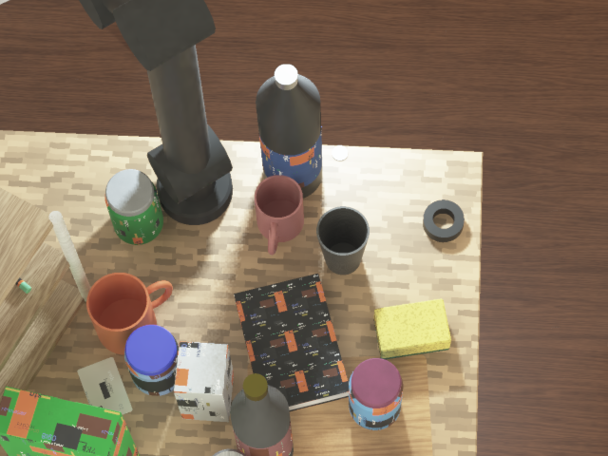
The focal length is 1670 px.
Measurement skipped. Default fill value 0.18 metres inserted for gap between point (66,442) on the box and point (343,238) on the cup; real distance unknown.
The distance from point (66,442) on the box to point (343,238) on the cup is 0.54 metres.
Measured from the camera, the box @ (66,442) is 2.09 metres away.
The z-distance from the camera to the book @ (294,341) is 2.34 metres.
